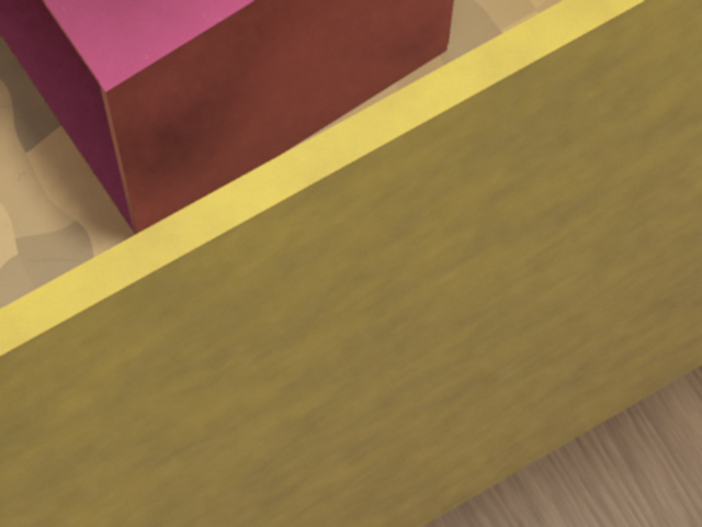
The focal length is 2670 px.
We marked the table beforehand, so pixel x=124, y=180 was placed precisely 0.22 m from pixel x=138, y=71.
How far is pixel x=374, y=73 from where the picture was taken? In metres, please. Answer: 2.36 m
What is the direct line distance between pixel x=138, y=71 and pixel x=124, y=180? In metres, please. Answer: 0.22 m
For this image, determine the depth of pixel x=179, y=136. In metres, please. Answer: 2.2 m
